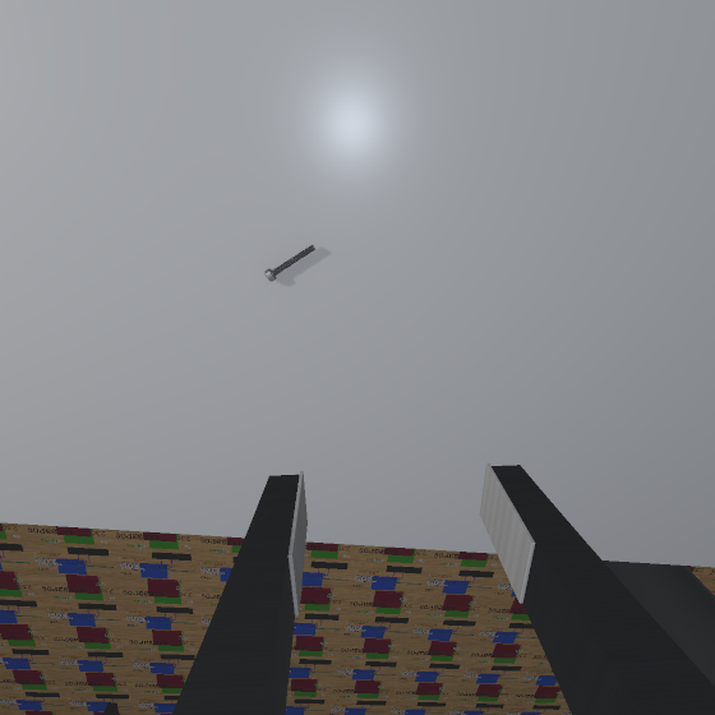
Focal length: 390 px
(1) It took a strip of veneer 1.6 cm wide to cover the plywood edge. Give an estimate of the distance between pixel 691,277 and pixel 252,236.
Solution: about 21.5 cm
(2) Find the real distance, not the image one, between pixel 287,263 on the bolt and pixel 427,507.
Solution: about 16.8 cm
